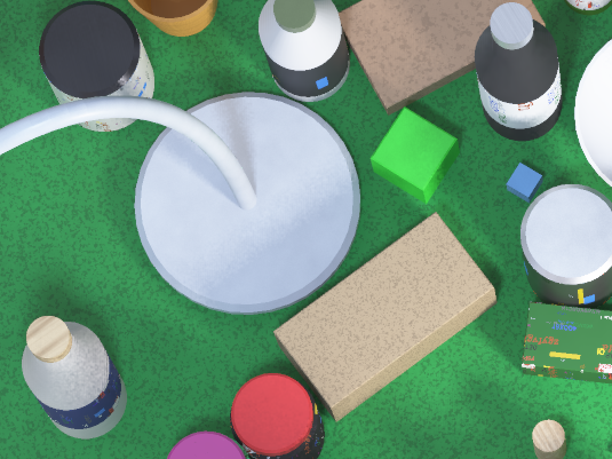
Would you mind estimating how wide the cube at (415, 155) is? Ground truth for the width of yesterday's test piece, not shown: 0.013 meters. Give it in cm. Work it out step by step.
Depth: about 377.9 cm
Endpoints: (385, 136), (445, 174)
Span in pixels = sqrt((445 - 385)^2 + (174 - 136)^2) = 71 px
Focal length: about 5140 px
True span = depth * span in pixels / focal length = 377.9 * 71 / 5140 = 5.2 cm
